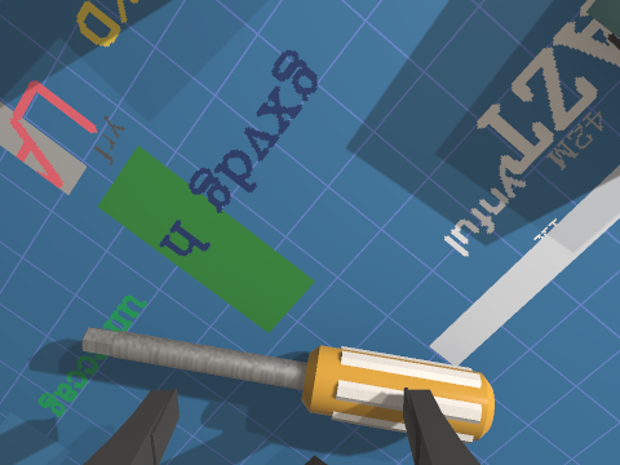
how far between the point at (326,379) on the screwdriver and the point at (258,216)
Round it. 5 centimetres
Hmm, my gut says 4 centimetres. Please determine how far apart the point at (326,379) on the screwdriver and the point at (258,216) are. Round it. 5 centimetres
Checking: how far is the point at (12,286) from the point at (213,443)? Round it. 9 centimetres
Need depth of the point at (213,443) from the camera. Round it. 19 centimetres
